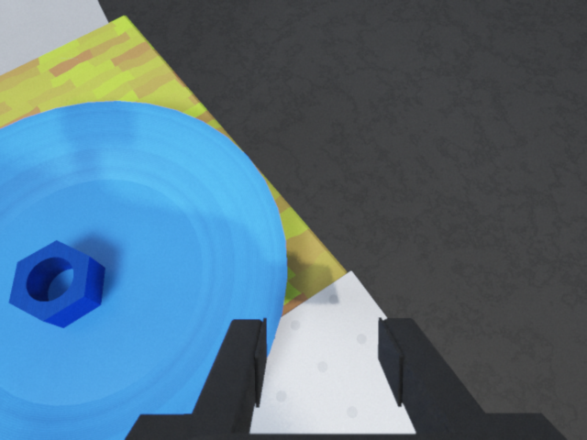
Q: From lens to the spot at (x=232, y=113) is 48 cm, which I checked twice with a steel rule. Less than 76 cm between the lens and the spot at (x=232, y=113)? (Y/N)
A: Y
